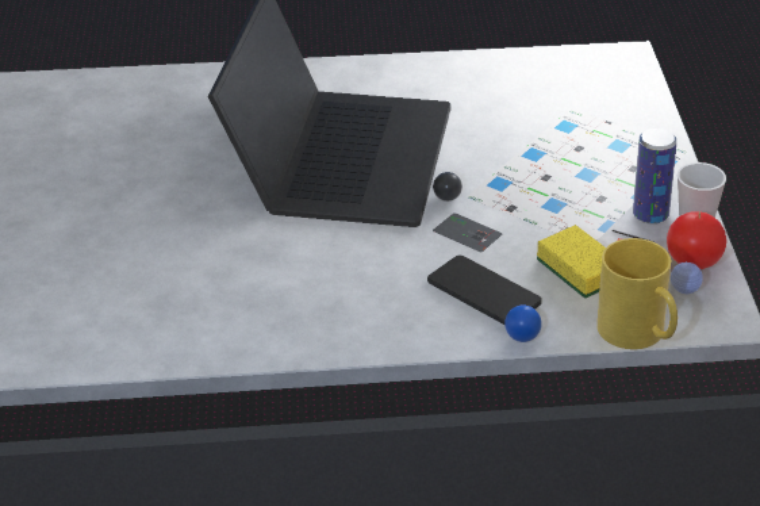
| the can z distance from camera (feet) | 7.2 |
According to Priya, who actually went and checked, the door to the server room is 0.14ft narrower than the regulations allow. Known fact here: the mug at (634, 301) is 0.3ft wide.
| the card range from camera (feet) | 7.4 |
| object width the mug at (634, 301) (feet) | 0.3 |
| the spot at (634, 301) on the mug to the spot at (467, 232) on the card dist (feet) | 1.1 |
